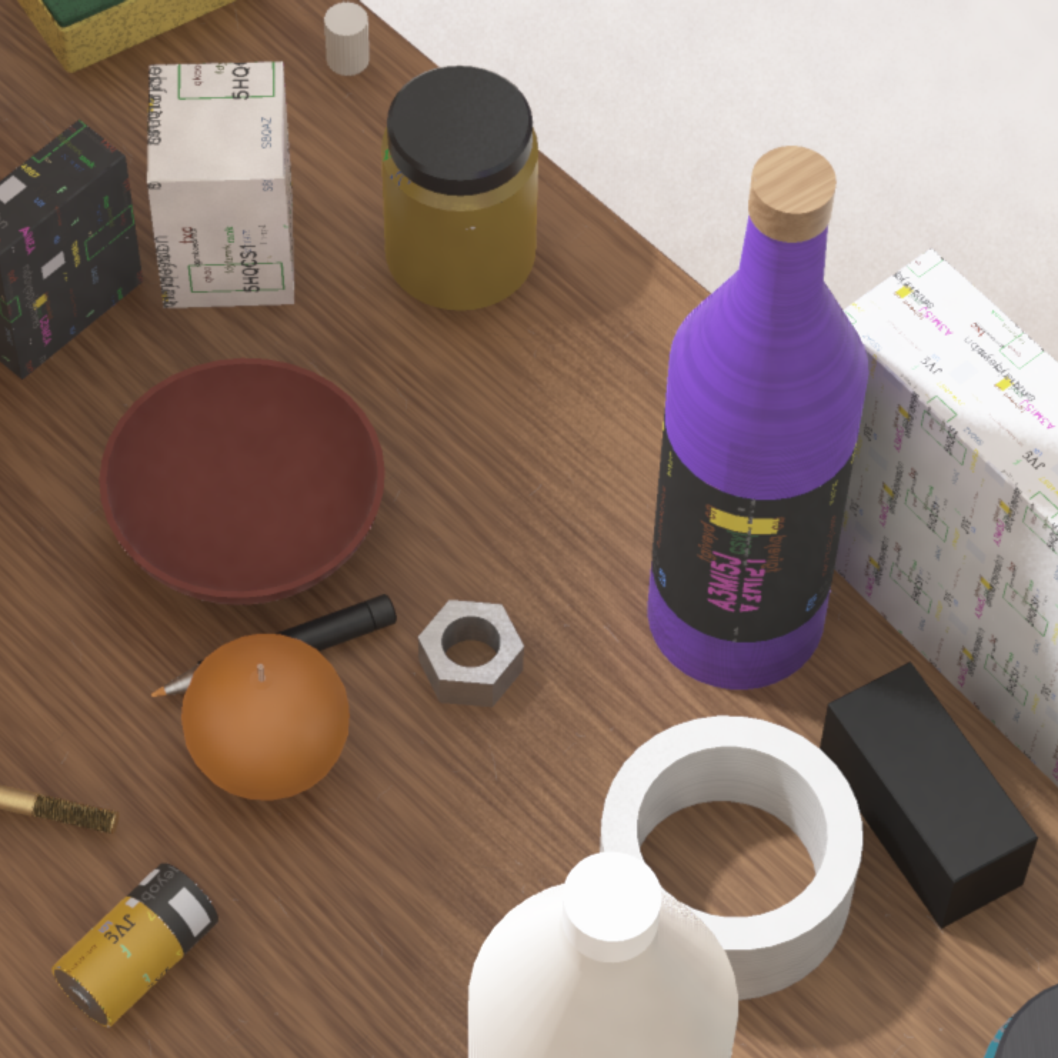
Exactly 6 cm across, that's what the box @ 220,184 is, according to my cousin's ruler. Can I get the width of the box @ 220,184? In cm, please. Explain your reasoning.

Actual size: about 6.0 cm (from the question)
There's nothing to calculate: the width is 6.0 cm.
